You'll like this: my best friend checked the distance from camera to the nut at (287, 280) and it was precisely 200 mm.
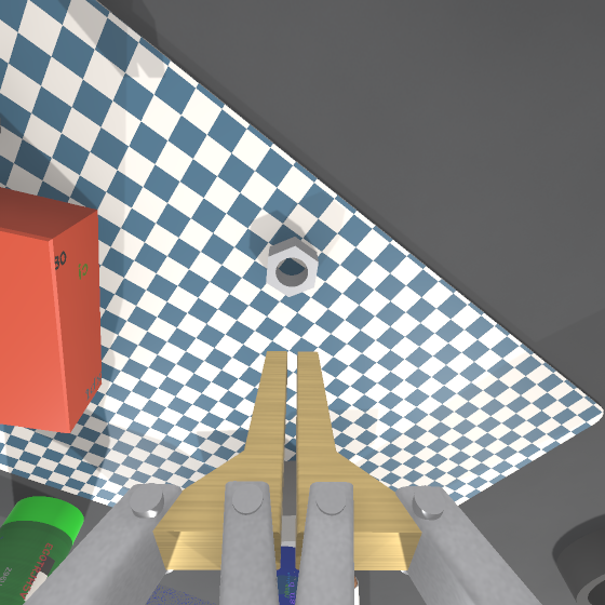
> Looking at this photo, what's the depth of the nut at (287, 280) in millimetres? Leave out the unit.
200
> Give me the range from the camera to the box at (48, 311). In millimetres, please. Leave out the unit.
165
